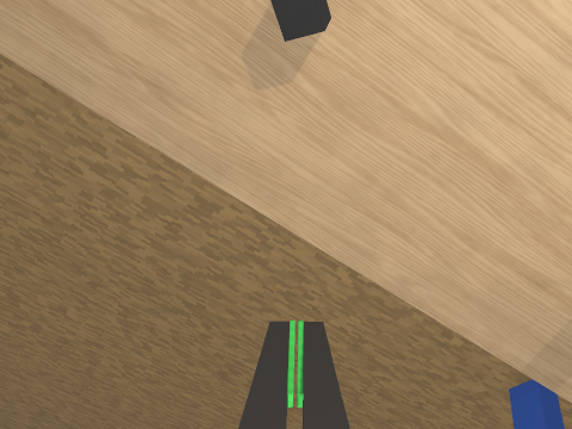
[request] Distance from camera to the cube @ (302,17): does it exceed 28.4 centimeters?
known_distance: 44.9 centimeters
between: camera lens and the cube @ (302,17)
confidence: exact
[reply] yep
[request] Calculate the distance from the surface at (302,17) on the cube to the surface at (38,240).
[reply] 242.2 centimeters
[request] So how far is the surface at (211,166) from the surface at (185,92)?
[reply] 11 centimeters
